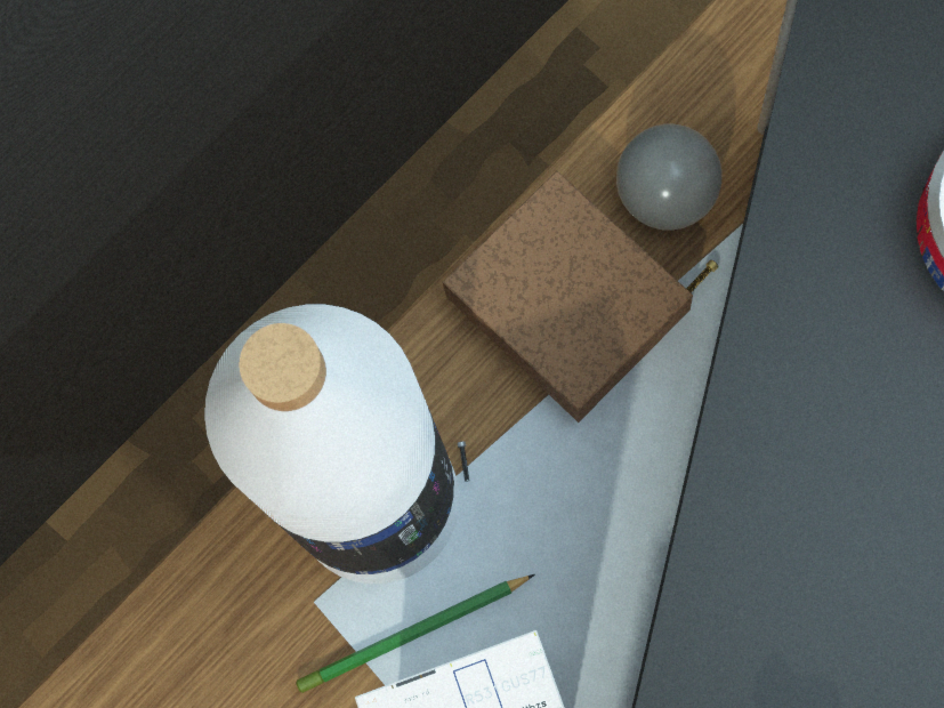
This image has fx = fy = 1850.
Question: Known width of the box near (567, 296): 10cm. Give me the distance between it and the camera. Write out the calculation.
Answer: Real size = 10.0 cm (your figure)
Edge pixels: (497, 227), (638, 361)
Size in the image = sqrt((638 - 497)**2 + (361 - 227)**2) = 195 px
Depth = focal length * real size / size in the image = 1850 * 10.0 / 195 = 94.9 cm
